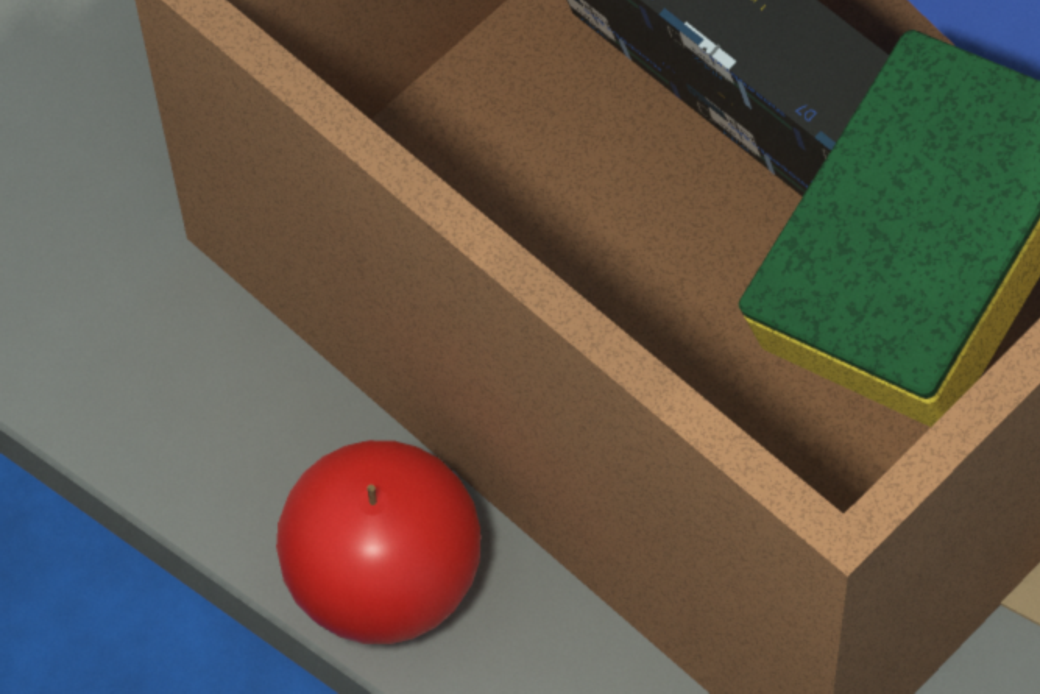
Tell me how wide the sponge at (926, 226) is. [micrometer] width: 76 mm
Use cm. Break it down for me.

Physical size ≈ 7.6 cm, as given
No estimate is needed, so the answer is 7.6 cm.
